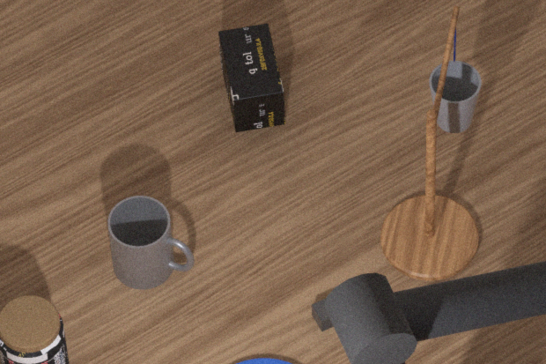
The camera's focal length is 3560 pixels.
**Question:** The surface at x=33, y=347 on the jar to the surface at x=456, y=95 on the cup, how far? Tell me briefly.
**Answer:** Just about 0.68 meters.

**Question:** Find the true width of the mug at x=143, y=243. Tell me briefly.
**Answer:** Probably around 0.09 meters.

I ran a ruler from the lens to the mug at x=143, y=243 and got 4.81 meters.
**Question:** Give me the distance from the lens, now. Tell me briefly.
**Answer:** 4.81 meters, going by the figure you gave.

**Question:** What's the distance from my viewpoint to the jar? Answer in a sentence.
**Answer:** The depth is 4.58 meters.

